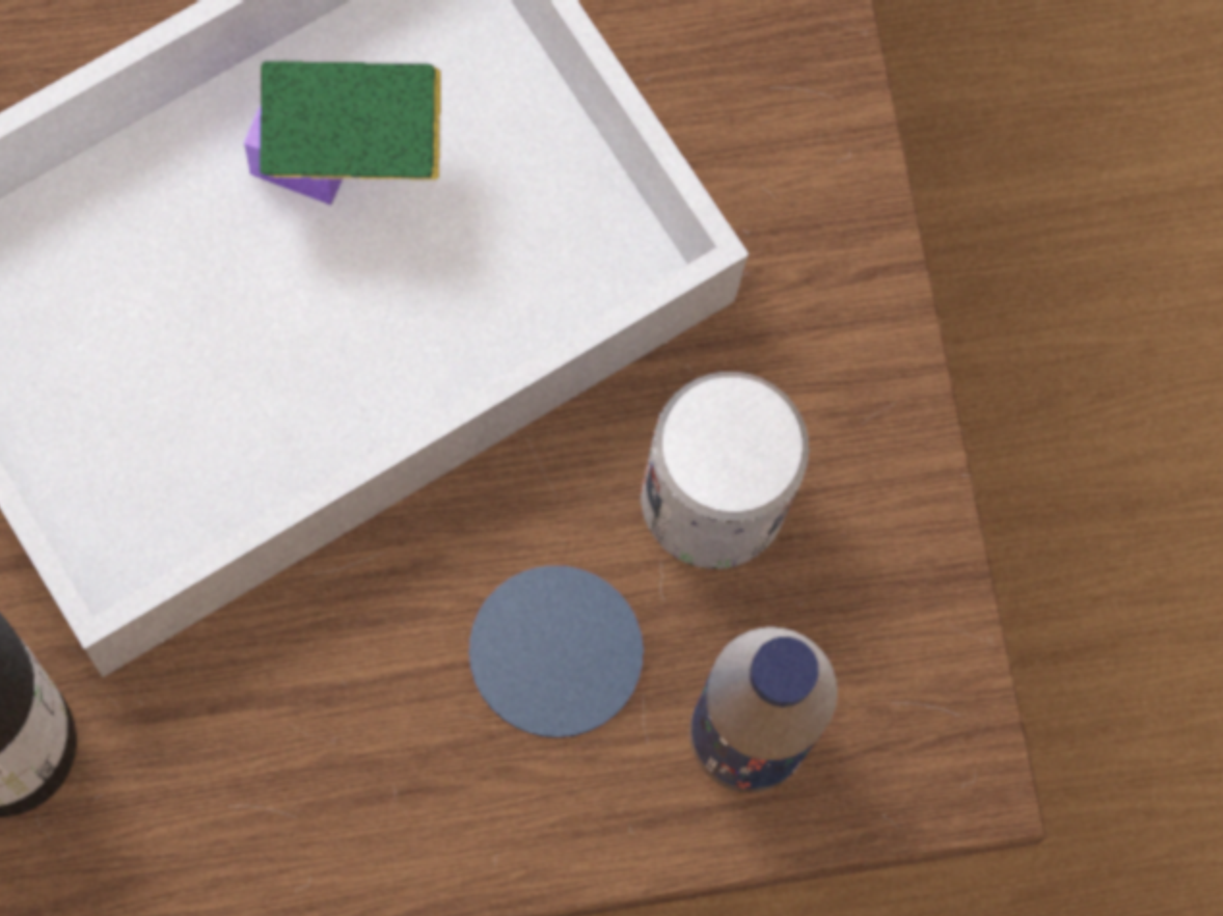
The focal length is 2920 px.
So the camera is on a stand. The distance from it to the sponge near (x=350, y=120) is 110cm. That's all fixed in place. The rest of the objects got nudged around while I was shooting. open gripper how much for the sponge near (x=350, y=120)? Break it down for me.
Distance = 110.0 cm (your figure)
Edges: (349, 178), (351, 62)
Size in the image = √((351 - 349)² + (178 - 62)²) = 116 px
Physical size = distance · size in the image / focal length = 110.0 · 116 / 2920 = 4.4 cm
